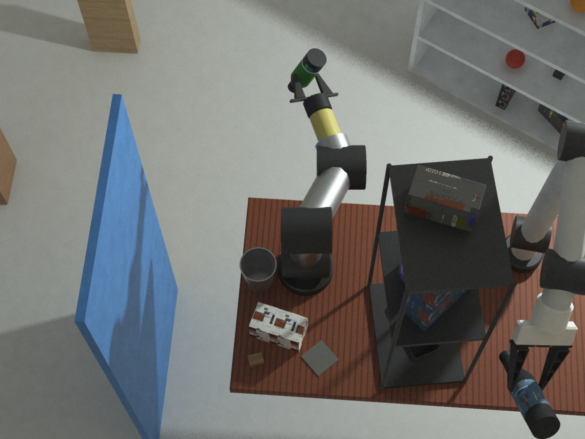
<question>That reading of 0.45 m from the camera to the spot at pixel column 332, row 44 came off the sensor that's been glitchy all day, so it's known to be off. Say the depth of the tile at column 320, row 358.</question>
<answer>about 2.48 m</answer>
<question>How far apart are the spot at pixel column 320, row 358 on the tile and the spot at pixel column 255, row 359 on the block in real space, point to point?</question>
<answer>about 0.16 m</answer>
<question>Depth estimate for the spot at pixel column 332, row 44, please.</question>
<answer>about 3.74 m</answer>
